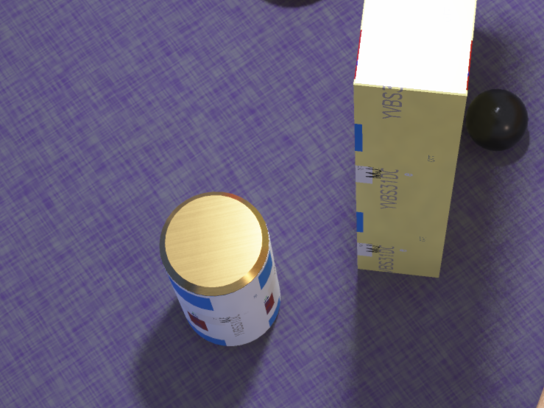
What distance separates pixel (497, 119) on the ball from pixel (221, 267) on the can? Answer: 232mm.
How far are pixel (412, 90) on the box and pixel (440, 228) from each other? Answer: 190mm.
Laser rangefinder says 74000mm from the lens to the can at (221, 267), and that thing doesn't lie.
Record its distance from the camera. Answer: That 74000mm doesn't fit this picture. I'd estimate 816mm.
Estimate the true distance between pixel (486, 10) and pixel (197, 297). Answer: 333mm.
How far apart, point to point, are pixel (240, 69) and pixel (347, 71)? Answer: 78mm.
